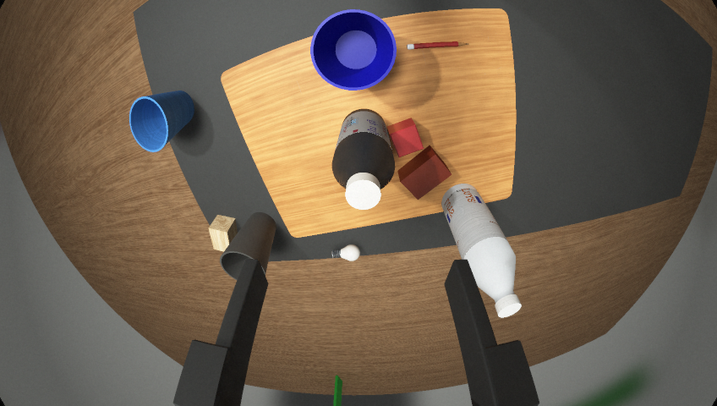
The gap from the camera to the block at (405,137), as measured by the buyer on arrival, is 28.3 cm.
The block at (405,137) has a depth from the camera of 28.3 cm.
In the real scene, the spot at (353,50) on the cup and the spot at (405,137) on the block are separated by 11.9 cm, point to point.
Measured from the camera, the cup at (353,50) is 25.2 cm away.
